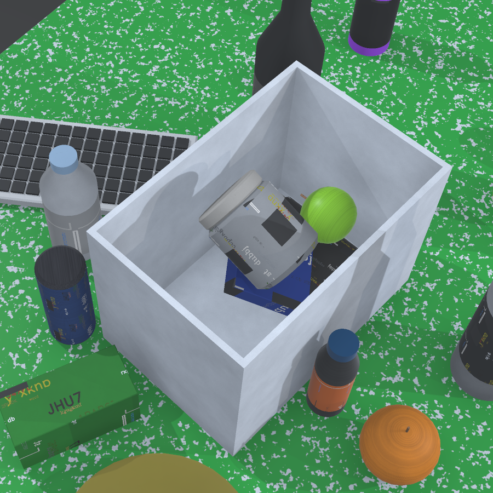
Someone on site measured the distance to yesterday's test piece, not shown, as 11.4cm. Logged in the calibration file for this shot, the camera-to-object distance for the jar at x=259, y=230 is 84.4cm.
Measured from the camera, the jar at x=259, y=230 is 84.4cm away.
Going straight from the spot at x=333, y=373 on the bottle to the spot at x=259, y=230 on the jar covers 15.3cm.
